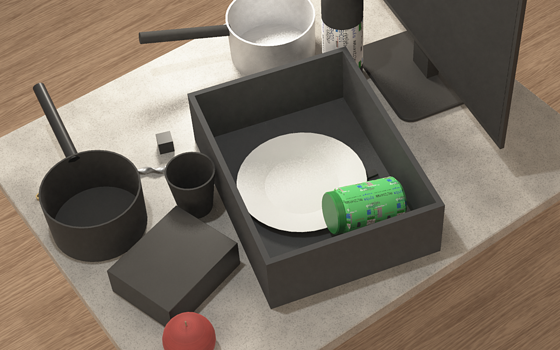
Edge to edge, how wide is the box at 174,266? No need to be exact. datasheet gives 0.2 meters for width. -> 0.2 meters
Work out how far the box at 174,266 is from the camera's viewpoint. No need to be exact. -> ~2 meters
